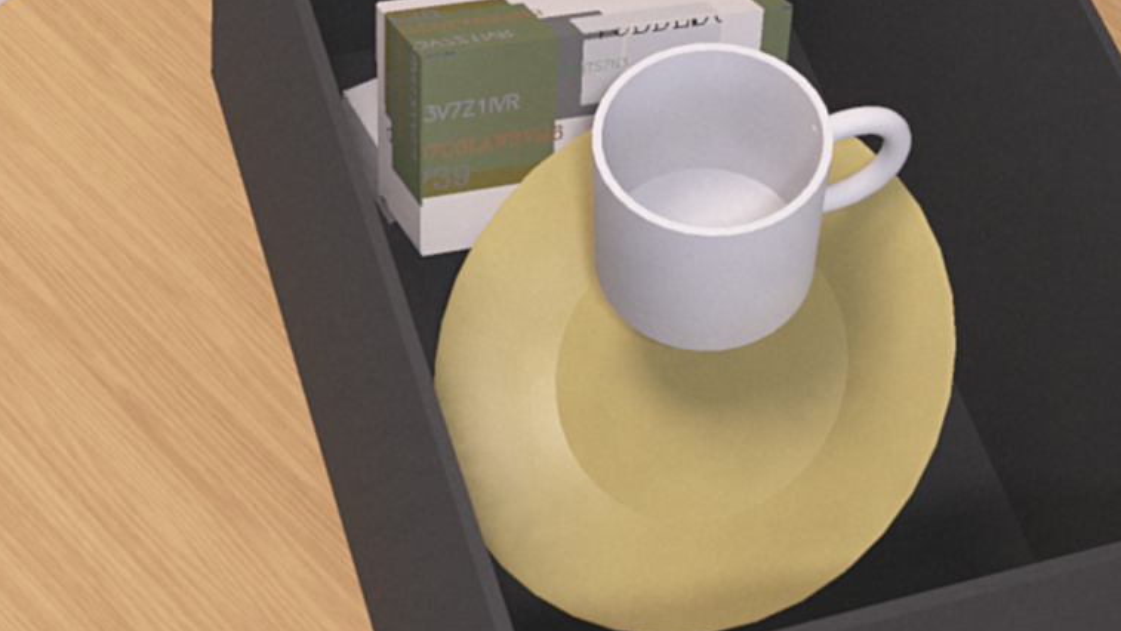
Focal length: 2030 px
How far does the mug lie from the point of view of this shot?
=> 32.3 inches
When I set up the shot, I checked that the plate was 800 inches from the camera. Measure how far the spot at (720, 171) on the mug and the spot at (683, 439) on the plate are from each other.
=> 4.3 inches
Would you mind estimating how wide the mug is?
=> 3.6 inches
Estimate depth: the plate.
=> That 800 inches doesn't fit this picture. I'd estimate 32.3 inches.
